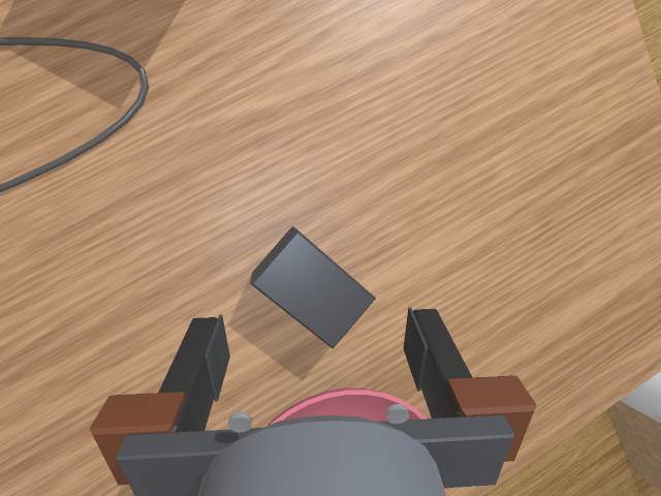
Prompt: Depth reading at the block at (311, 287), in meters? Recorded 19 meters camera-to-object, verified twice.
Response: It looks closer to 0.209 meters, so I'd double-check that 19 meters.

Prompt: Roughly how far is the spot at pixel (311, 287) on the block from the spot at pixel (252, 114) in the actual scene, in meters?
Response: It's about 0.119 meters.

